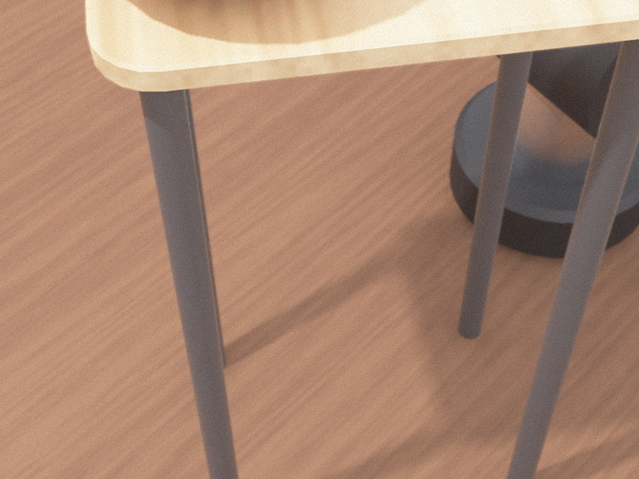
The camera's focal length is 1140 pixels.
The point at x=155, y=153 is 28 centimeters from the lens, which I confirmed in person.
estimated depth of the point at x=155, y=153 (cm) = 28
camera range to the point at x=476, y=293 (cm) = 49.7
